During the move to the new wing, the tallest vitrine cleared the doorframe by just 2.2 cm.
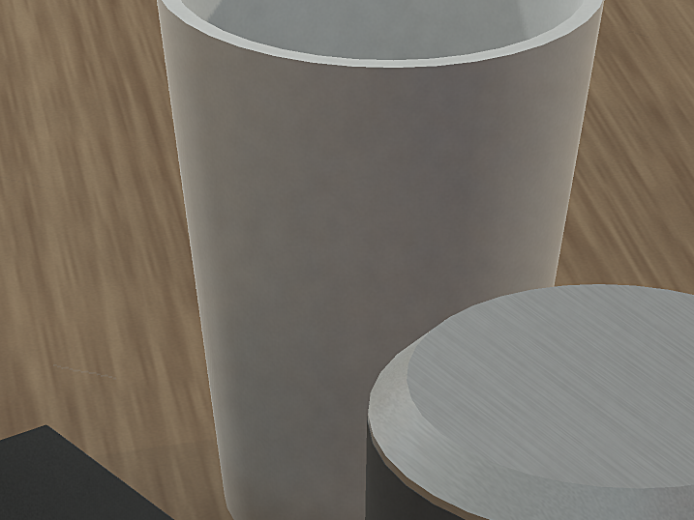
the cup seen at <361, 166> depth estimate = 52 cm
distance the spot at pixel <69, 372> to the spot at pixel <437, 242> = 12.1 cm
